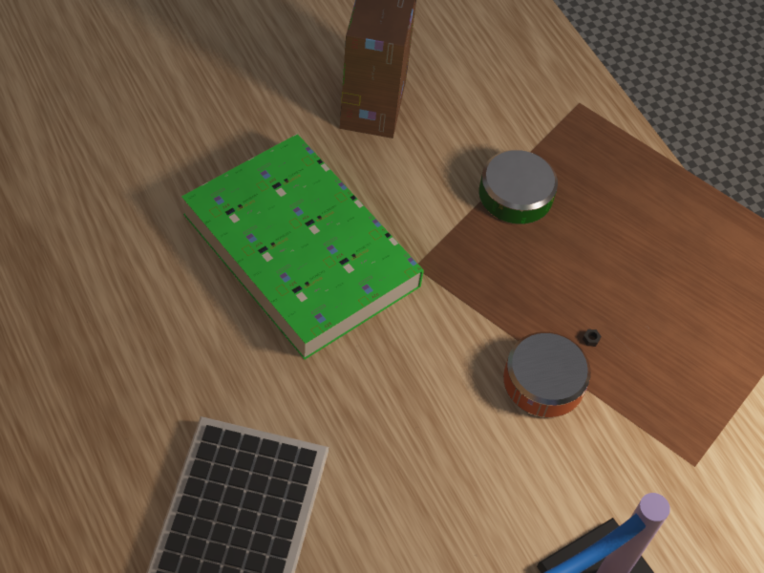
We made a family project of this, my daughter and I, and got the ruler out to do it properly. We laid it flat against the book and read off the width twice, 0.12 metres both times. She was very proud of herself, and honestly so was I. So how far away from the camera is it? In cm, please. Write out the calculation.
Real size = 12.0 cm (given)
Opposite edges: (245, 287), (355, 196)
Size in the image = √((355 - 245)² + (287 - 196)²) = 143 px
Focal length ≈ 1250 px
Distance = focal length × real size / size in the image = 1250 × 12.0 / 143 = 104.9 cm
